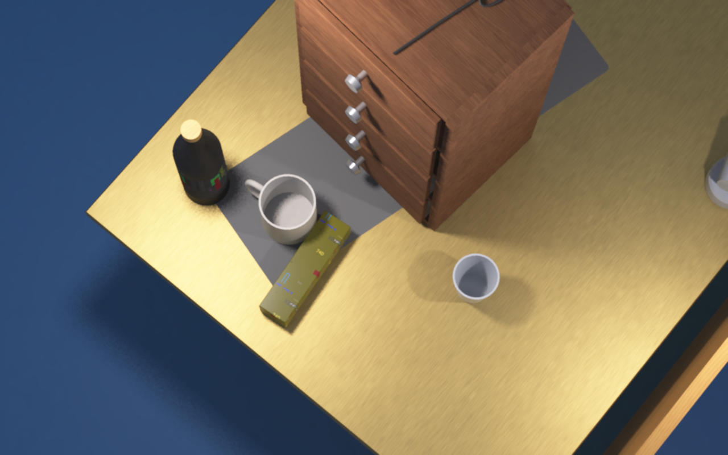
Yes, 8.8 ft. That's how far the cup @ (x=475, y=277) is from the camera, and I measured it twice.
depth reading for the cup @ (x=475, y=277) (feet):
8.8
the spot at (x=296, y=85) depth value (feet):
9
